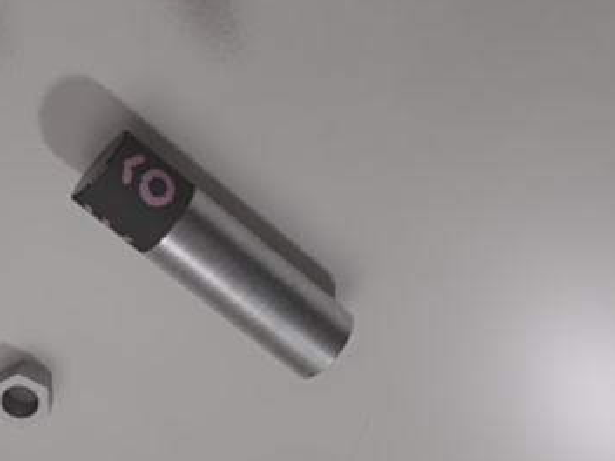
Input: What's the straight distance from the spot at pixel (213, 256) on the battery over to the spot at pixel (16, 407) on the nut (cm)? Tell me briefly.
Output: ~6.7 cm
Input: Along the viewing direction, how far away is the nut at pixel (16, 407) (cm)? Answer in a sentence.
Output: The nut at pixel (16, 407) sits about 24.4 cm away.
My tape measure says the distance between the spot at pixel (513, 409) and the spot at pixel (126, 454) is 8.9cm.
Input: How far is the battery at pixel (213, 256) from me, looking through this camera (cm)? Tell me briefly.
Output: 20.4 cm.
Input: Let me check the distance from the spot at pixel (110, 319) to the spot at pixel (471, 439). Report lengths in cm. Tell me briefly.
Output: Straight line: 8.7 cm.
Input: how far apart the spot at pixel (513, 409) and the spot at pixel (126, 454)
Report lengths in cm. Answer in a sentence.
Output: You said it's 8.9 cm.
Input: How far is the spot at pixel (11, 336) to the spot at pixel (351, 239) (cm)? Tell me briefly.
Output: Straight line: 7.7 cm.
